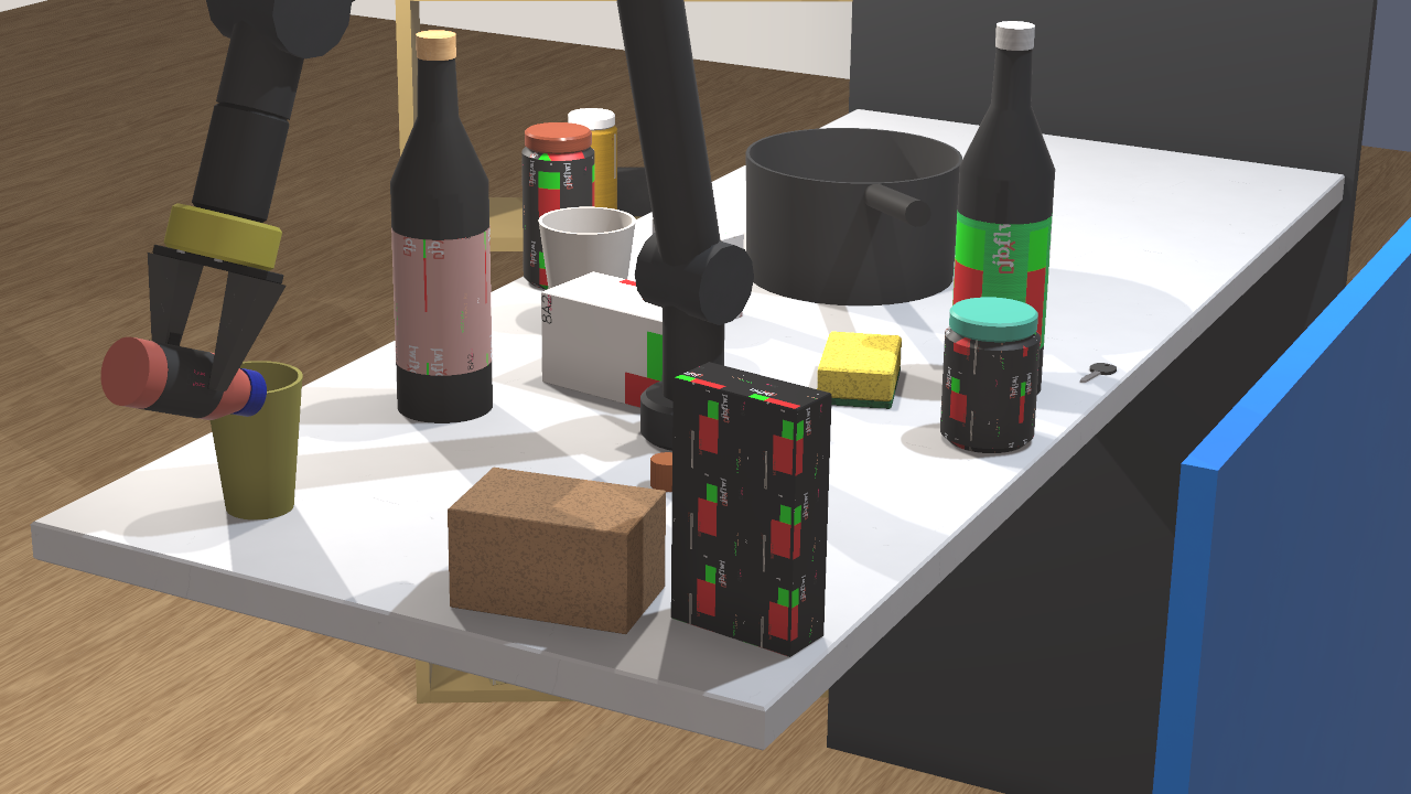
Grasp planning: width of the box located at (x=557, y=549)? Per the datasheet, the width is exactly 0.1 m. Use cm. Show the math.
True span ≈ 10.0 cm (your figure)
So the width is 10.0 cm.
